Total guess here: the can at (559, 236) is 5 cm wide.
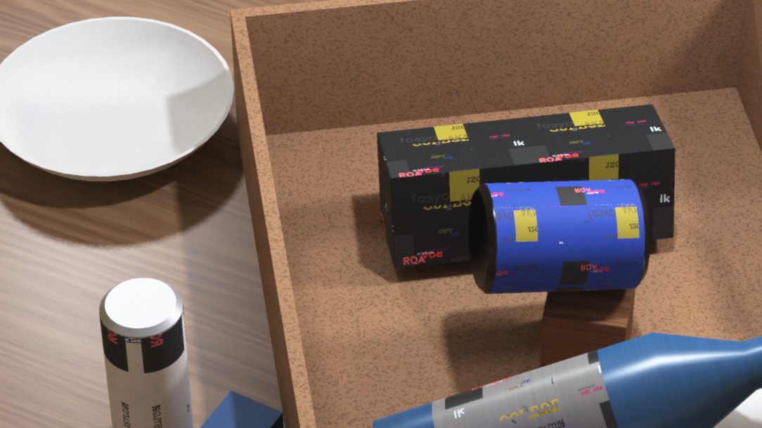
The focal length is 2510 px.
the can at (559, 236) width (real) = 7 cm.
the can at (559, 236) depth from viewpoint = 165 cm.
